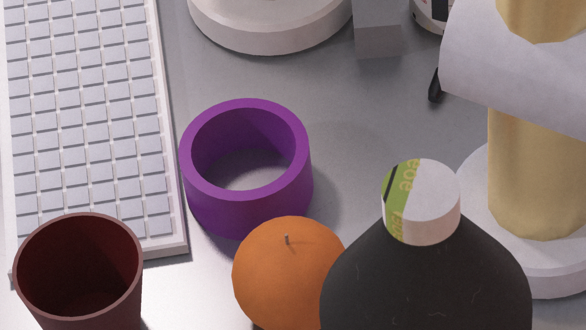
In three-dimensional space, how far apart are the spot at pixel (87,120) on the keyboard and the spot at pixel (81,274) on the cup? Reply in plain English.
Approximately 0.5 feet.
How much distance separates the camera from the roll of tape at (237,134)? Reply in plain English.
I'd estimate 4.5 feet.
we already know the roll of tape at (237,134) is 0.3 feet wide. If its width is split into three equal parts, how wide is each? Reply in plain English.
It works out to 0.1 feet.
